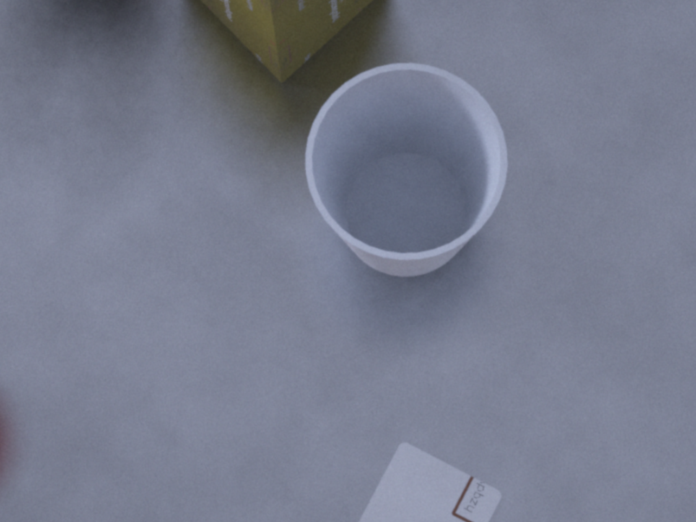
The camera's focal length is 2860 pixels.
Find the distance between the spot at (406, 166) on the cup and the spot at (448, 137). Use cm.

approx. 4 cm

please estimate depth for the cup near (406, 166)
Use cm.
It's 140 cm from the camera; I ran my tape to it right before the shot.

140 cm

